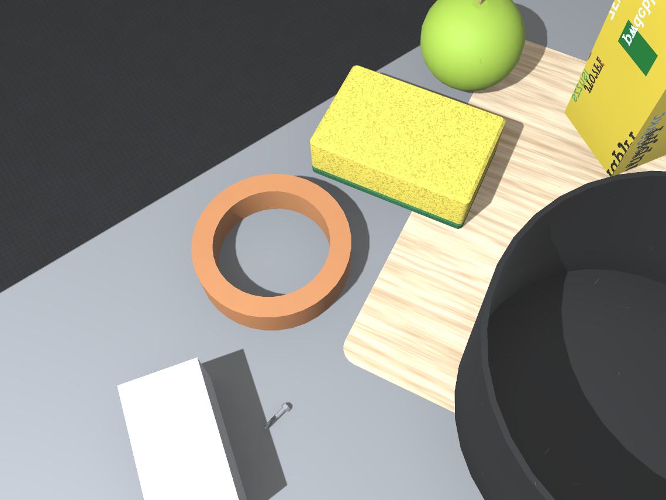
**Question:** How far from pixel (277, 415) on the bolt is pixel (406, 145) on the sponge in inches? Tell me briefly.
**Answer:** My estimate is 7.6 inches.

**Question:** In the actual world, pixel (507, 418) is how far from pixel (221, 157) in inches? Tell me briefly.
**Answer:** 47.2 inches or so.

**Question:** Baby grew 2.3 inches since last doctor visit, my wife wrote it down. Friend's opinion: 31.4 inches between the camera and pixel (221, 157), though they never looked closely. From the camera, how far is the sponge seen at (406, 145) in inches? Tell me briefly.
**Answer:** It's roughly 18.4 inches from the lens.

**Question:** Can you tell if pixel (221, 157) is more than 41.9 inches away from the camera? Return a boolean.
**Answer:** true

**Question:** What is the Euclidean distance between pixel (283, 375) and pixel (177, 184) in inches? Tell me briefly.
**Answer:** Looks like 44.3 inches.

